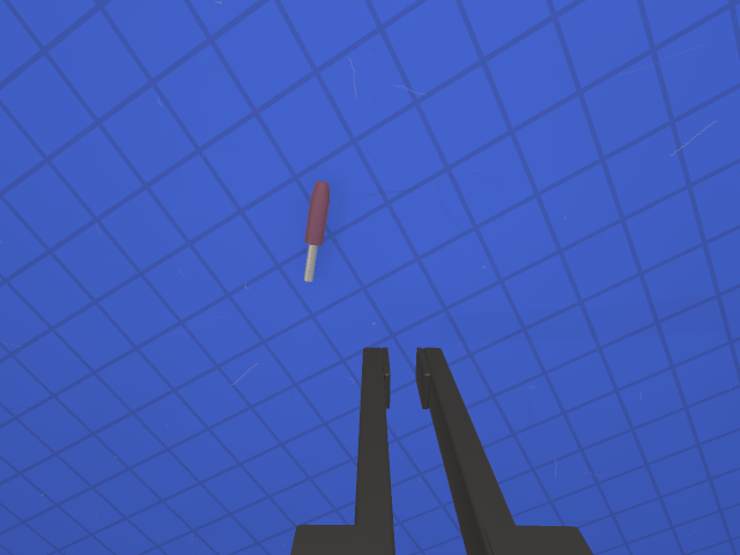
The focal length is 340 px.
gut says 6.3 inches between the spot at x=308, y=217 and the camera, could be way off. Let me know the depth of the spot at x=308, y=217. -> 5.6 inches
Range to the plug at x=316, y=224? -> 5.5 inches
